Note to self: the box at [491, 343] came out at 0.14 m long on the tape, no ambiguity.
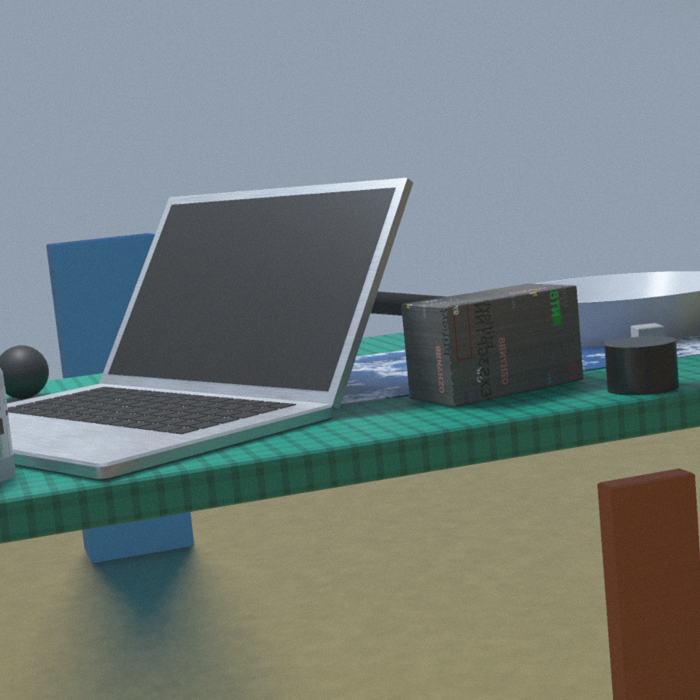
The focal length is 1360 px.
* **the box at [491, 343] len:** 0.14 m
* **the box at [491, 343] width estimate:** 0.084 m
